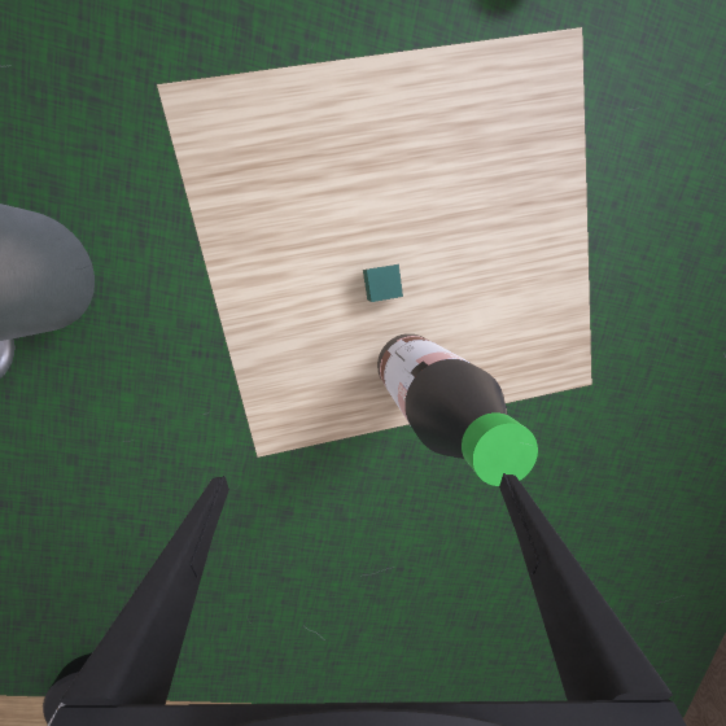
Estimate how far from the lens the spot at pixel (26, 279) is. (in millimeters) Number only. 221
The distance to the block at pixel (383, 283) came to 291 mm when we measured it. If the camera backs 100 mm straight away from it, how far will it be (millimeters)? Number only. 391
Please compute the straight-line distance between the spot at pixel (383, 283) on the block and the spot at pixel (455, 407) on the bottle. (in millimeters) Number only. 138
